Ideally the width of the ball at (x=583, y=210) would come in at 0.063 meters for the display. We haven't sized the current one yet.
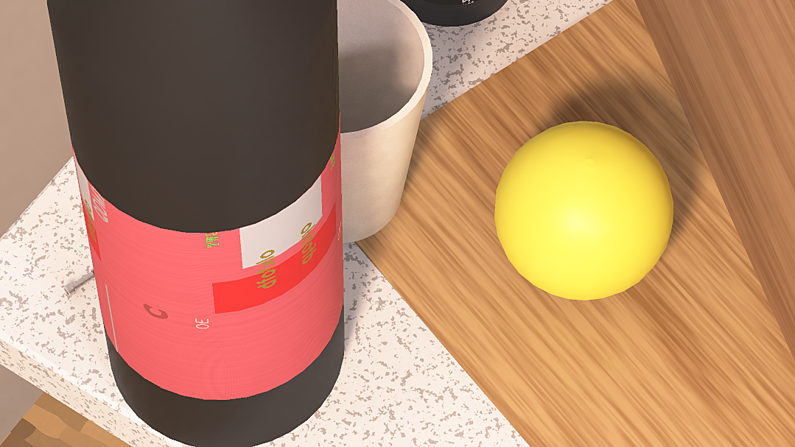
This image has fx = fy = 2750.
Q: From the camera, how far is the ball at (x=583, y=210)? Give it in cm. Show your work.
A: Real span ≈ 6.6 cm
Edges: (504, 250), (663, 171)
Span in pixels = sqrt((663 - 504)^2 + (250 - 171)^2) = 178 px
Distance from the camera = focal length * real span / span in pixels = 2750 * 6.6 / 178 = 102.0 cm
